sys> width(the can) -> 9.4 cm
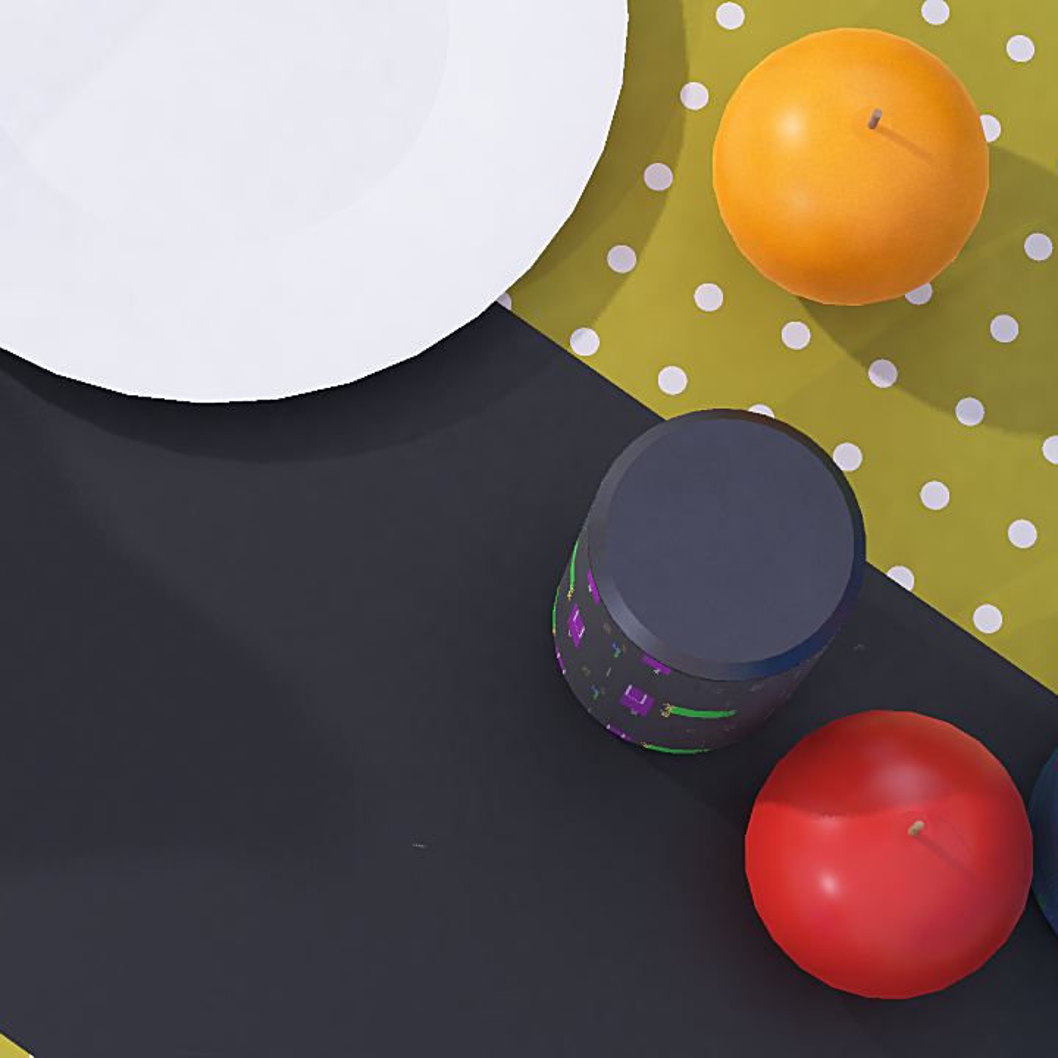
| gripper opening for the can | 9.4 cm |
